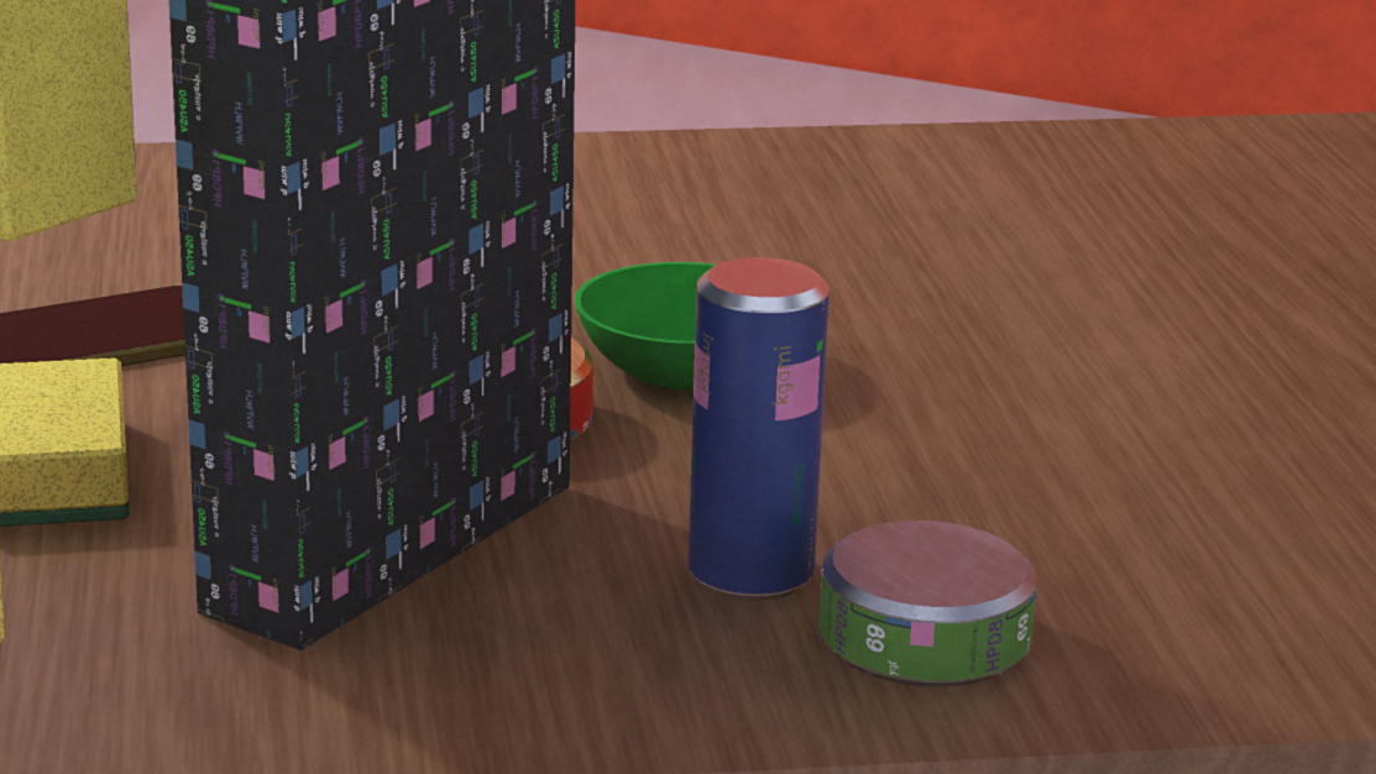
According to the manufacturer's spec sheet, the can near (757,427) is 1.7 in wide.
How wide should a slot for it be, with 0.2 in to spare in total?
1.9 in

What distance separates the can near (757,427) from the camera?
37.8 in

